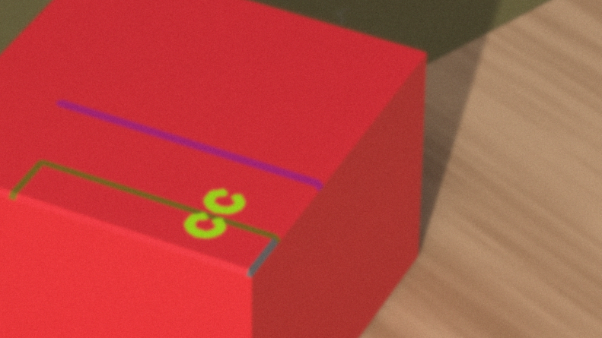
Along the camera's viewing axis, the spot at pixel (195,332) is 20.3 inches out.
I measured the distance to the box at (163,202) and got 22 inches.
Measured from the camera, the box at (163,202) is 22 inches away.
